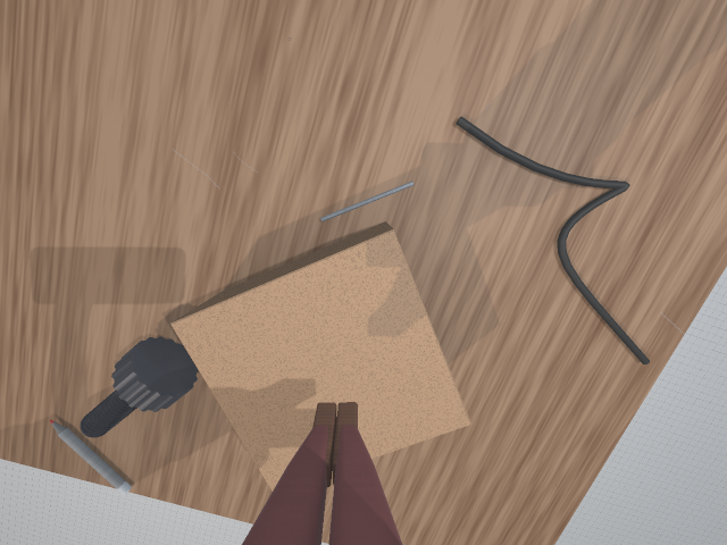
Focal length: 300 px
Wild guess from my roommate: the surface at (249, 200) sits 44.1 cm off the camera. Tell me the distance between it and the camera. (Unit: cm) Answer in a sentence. It's roughly 21 cm from the lens.
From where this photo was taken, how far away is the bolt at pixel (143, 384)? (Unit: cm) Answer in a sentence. Its depth is about 19 cm.
